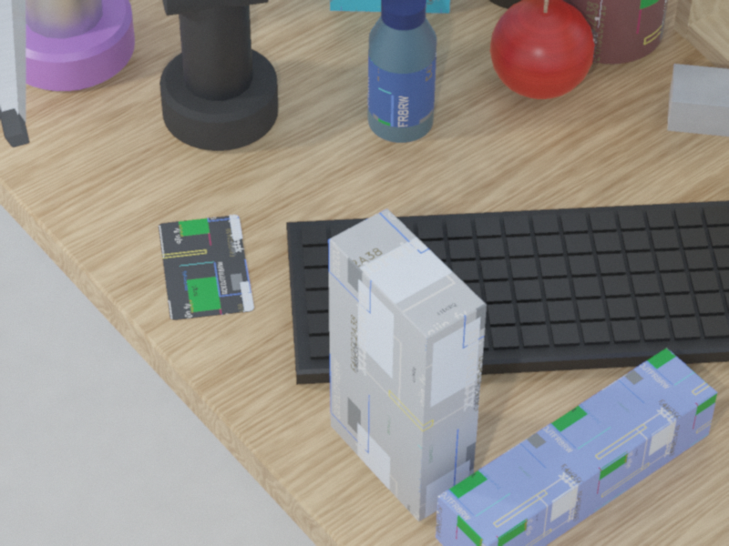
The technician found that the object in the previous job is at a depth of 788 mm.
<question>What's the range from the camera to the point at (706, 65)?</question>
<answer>1476 mm</answer>
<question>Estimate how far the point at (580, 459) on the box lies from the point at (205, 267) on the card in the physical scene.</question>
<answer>298 mm</answer>
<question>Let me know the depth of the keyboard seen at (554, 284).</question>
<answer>1311 mm</answer>
